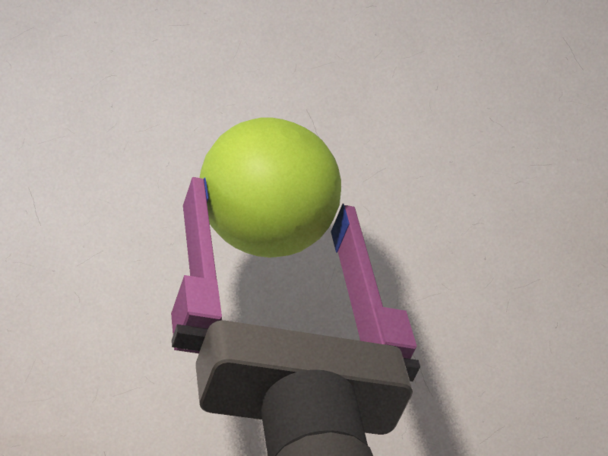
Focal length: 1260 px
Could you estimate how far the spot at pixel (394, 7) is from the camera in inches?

37 in

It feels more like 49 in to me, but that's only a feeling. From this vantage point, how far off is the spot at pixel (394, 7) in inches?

37 in

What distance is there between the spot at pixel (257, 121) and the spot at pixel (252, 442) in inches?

8 in

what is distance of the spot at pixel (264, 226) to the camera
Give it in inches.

27 in

